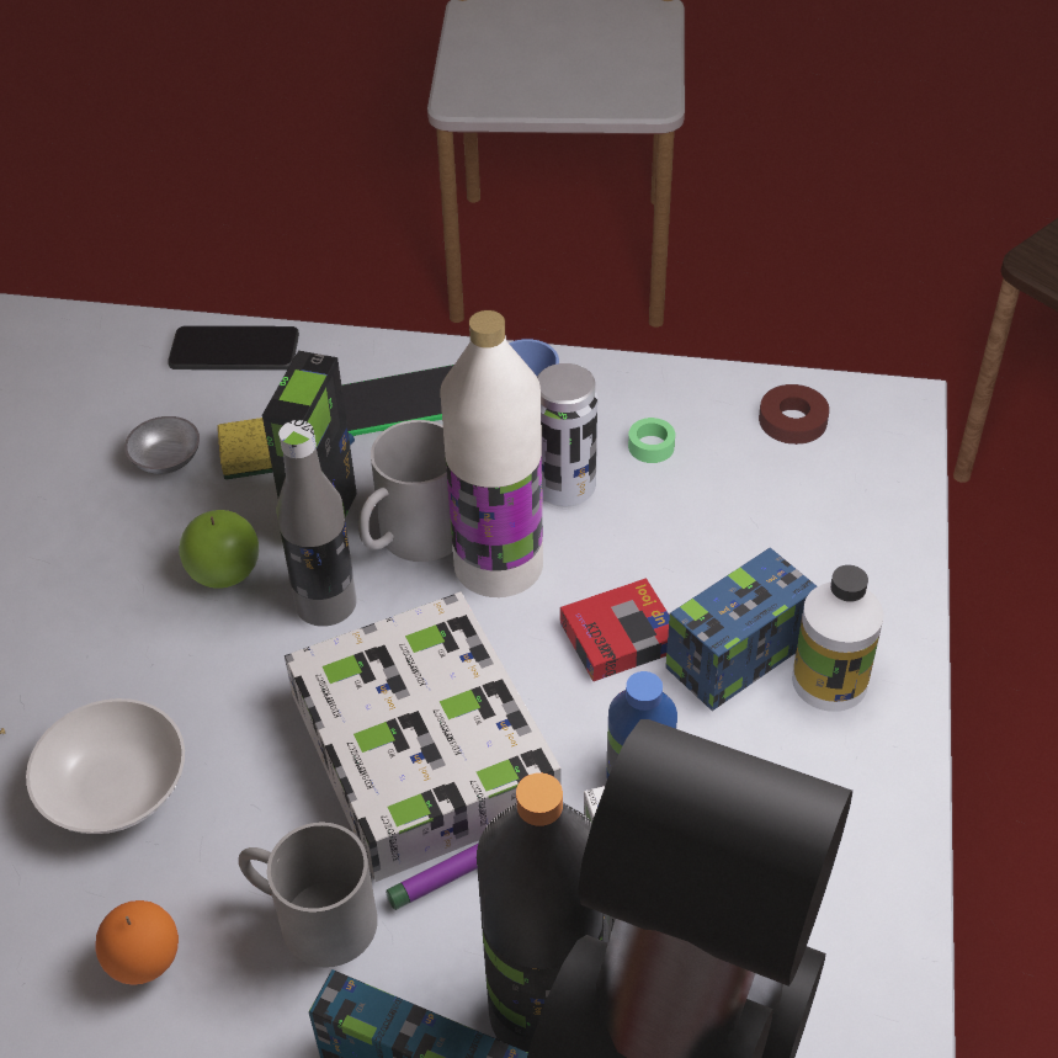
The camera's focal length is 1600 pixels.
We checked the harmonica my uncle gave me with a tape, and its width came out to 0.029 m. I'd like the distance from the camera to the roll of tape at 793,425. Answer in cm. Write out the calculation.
Real span ≈ 7.1 cm
Opposite edges: (759, 414), (828, 414)
Span in pixels = 828 - 759 = 69 px
Distance = focal length · real span / span in pixels = 1600 · 7.1 / 69 = 164.6 cm
